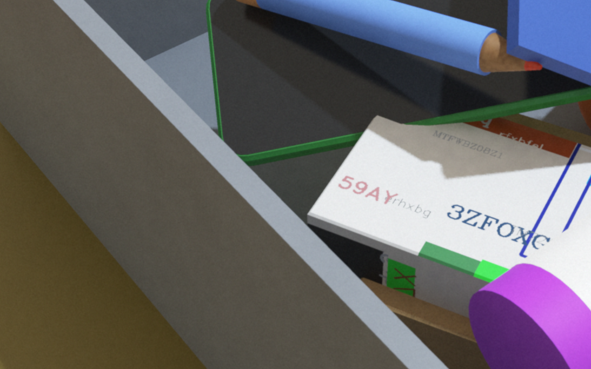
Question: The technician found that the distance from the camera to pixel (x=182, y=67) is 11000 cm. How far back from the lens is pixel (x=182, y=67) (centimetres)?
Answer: That 11000 cm doesn't fit this picture. I'd estimate 61.3 cm.

